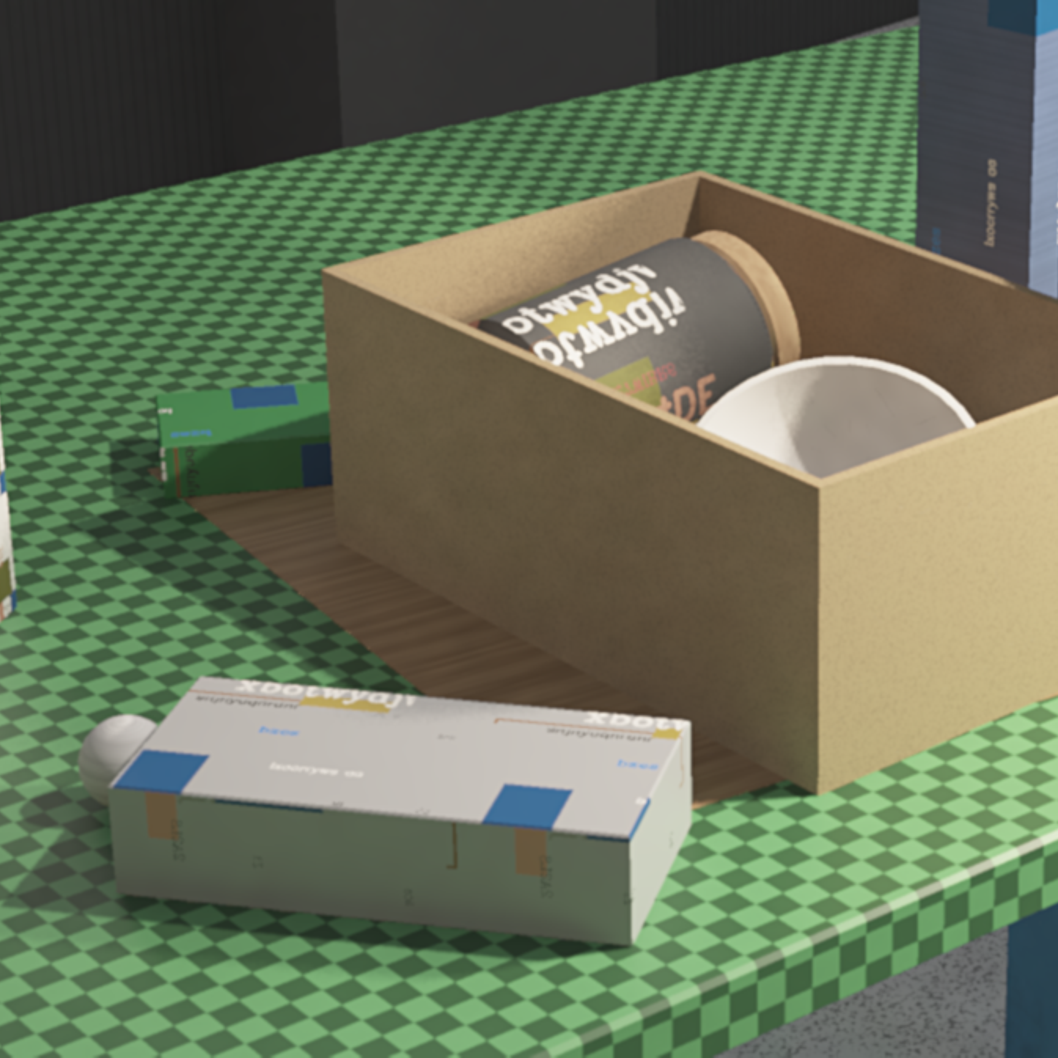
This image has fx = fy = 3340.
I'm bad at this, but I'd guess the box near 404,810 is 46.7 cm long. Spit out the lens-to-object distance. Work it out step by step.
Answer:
True size ≈ 19.1 cm
Endpoints: (112, 783), (684, 836)
Size in the image = √((684 - 112)² + (836 - 783)²) = 574 px
Depth = focal length · true size / size in the image = 3340 · 19.1 / 574 = 111.1 cm
